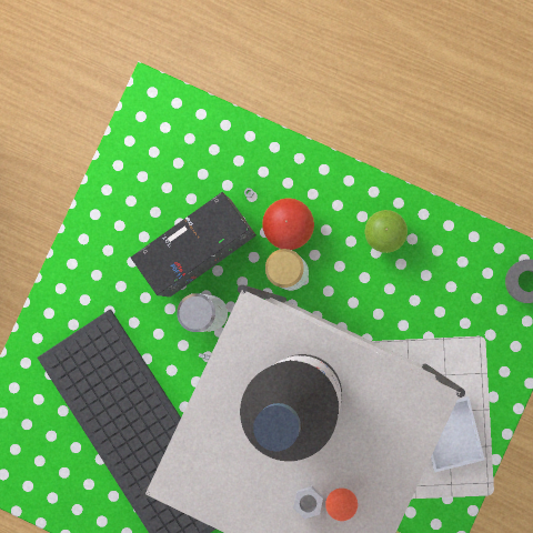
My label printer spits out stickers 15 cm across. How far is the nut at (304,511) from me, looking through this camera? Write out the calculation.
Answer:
Real size ≈ 2.8 cm
Opposite edges: (297, 491), (319, 512)
Apparent size = √((319 - 297)² + (512 - 491)²) = 30 px
Focal length ≈ 990 px
Distance from the camera = focal length × real size / apparent size = 990 × 2.8 / 30 = 92.4 cm
